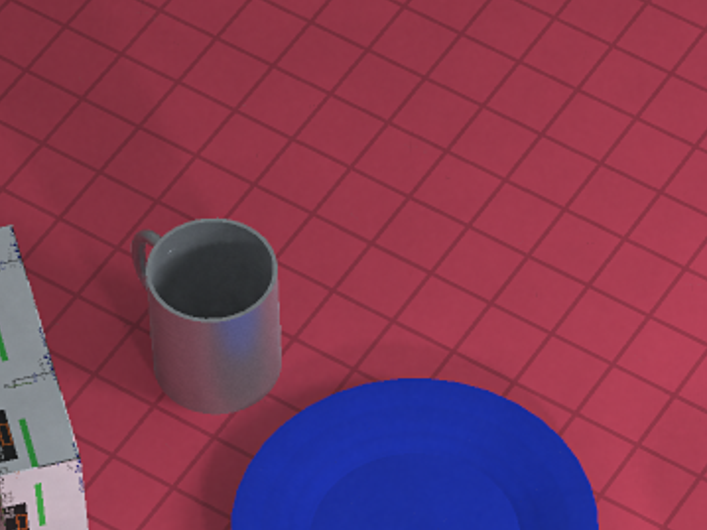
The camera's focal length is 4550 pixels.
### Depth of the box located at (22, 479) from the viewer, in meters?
2.81

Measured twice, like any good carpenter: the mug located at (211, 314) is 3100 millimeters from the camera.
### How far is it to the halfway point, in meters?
1.55

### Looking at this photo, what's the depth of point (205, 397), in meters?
3.04

